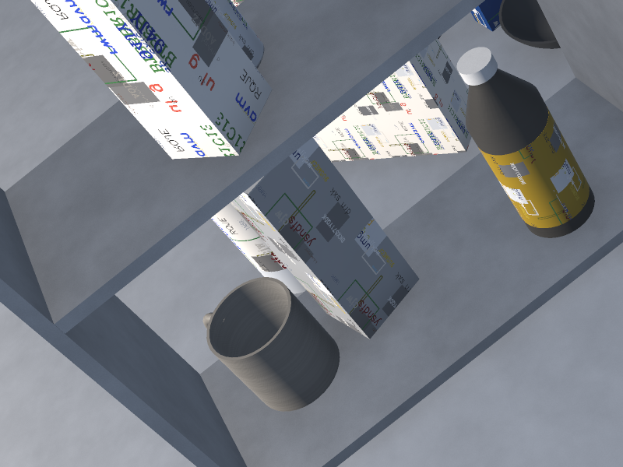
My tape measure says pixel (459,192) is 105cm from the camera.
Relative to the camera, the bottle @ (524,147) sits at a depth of 88cm.
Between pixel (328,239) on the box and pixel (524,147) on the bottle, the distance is 17cm.
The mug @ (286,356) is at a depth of 94cm.
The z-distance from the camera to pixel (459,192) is 105cm.
